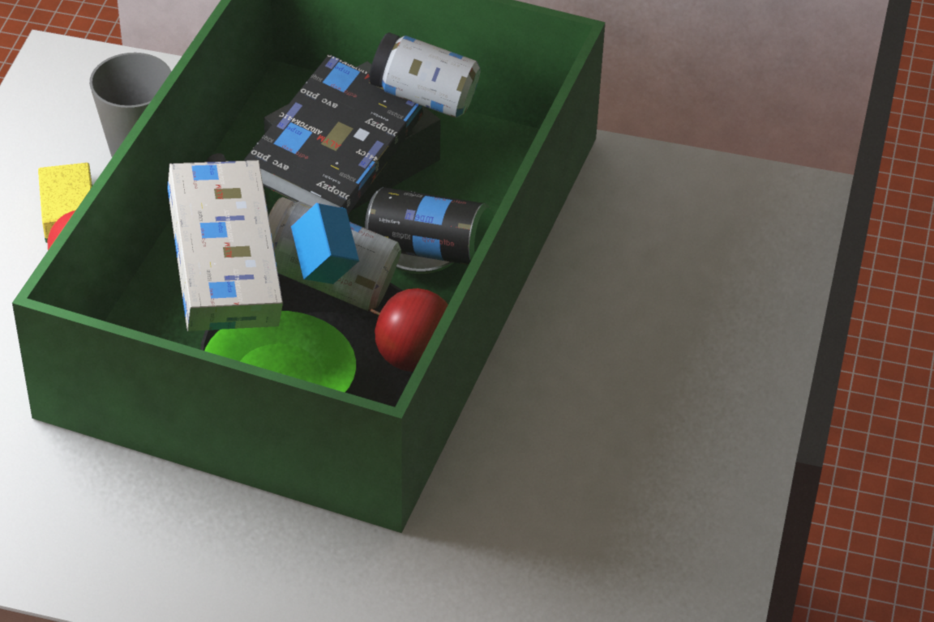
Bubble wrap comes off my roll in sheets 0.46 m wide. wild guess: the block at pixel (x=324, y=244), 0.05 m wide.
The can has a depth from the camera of 2.47 m.
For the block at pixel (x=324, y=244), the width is 0.06 m.
